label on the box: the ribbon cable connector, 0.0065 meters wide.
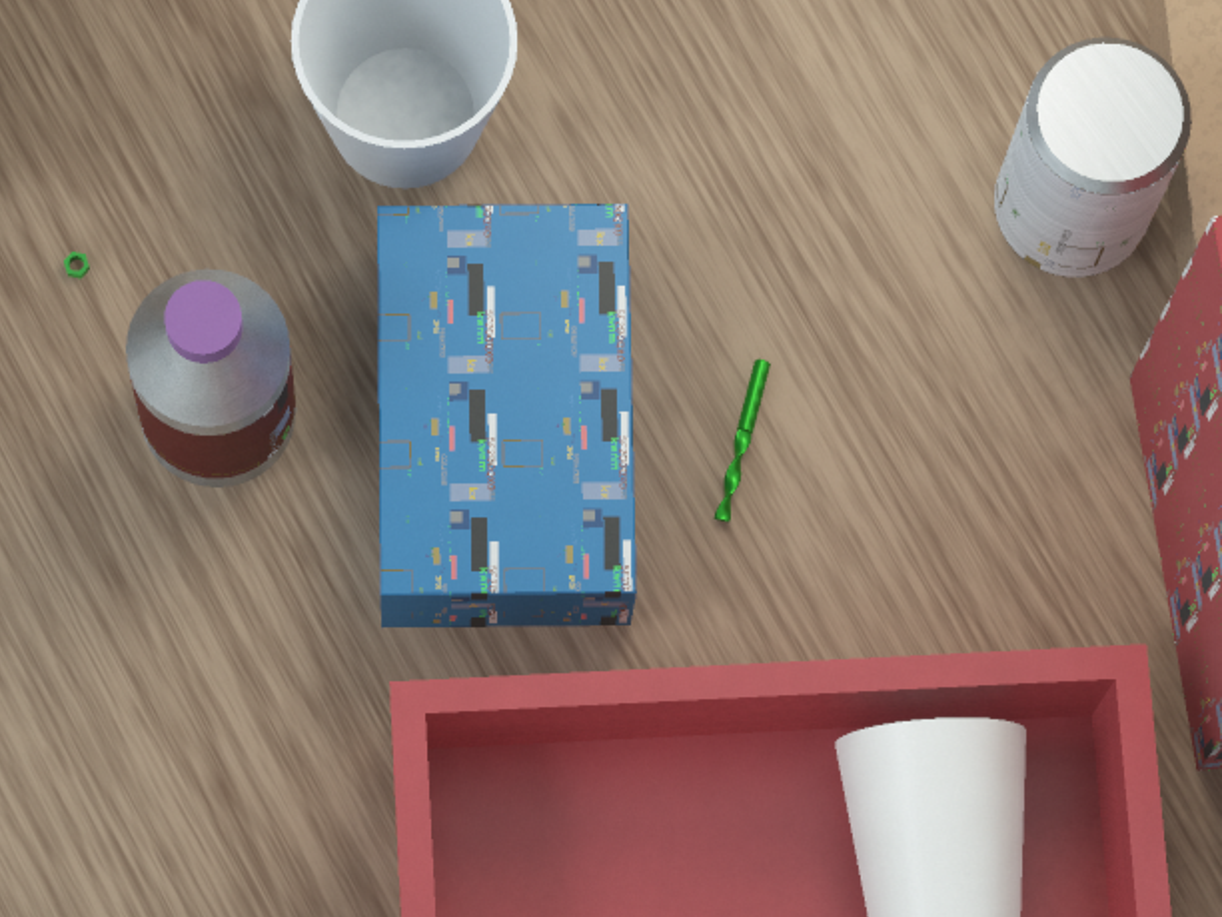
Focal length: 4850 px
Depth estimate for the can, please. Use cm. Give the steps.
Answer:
Physical span ≈ 6.5 cm
Edges: (1018, 123), (1165, 191)
Span in the image = √((1165 − 1018)² + (191 − 123)²) = 162 px
Depth = focal length × physical span / span in the image = 4850 × 6.5 / 162 = 194.6 cm
